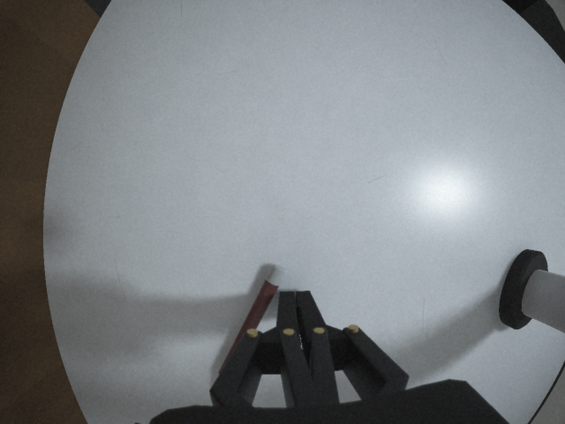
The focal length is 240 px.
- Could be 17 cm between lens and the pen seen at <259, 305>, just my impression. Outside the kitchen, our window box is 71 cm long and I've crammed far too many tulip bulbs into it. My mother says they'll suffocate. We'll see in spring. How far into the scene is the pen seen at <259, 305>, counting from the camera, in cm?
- 14 cm.
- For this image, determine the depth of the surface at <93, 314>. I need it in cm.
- Its depth is about 15 cm.
